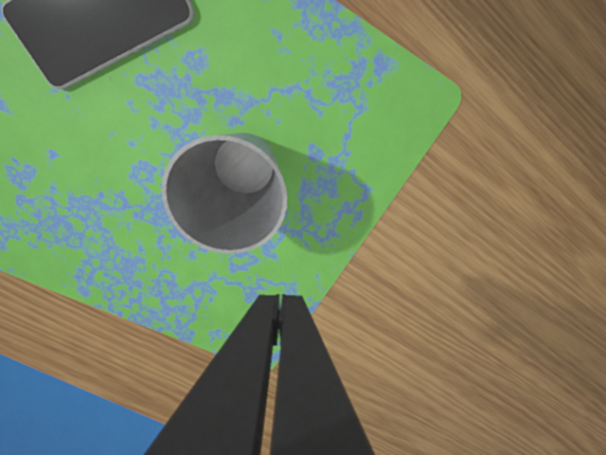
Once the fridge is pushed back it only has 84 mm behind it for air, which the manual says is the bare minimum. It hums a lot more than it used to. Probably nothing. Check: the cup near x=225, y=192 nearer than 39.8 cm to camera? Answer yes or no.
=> Yes.
